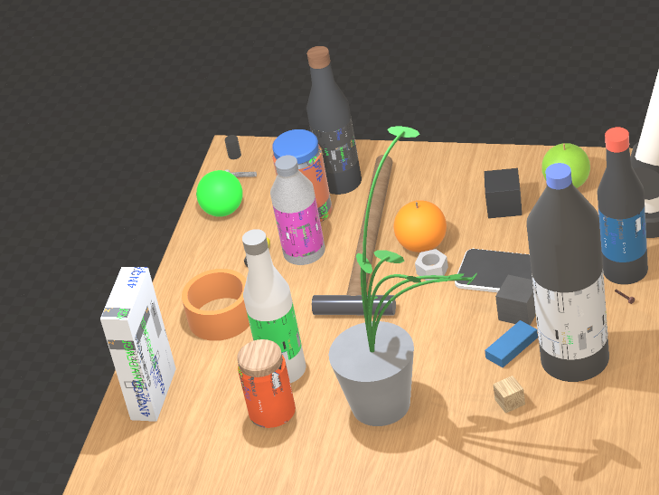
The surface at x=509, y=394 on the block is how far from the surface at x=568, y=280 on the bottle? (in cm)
17 cm.
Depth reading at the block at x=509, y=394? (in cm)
251 cm.
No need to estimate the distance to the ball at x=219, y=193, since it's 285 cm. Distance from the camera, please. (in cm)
285 cm.
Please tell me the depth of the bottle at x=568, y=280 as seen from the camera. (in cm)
243 cm.
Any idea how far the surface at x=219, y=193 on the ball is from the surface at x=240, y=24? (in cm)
174 cm.
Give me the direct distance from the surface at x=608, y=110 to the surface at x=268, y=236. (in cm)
145 cm.
